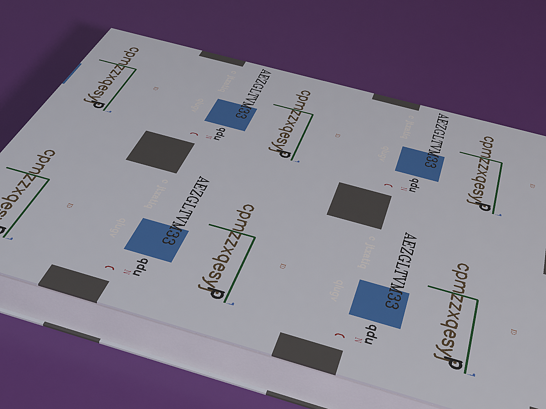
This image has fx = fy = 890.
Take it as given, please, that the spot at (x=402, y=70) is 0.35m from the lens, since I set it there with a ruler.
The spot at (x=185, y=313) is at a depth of 0.226m.
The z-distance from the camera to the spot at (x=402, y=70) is 0.35m.
